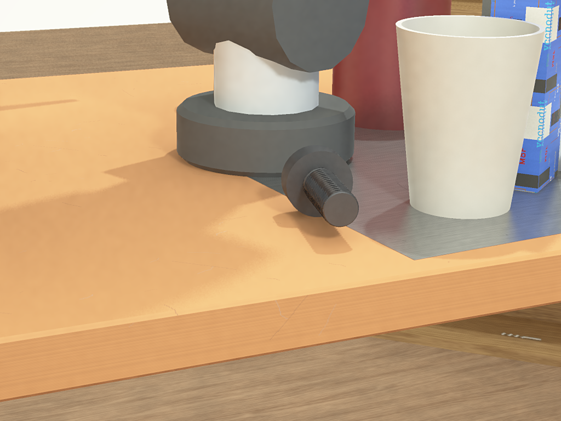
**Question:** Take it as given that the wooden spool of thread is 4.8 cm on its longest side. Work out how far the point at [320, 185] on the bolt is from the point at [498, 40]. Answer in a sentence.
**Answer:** Measured point to point, the point at [320, 185] on the bolt and the point at [498, 40] are 12.1 cm apart.

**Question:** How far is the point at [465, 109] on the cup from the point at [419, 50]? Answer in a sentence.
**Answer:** Going straight from the point at [465, 109] on the cup to the point at [419, 50] covers 4.1 cm.

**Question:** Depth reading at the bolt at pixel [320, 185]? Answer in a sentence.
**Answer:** Relative to the camera, the bolt at pixel [320, 185] sits at a depth of 68.6 cm.

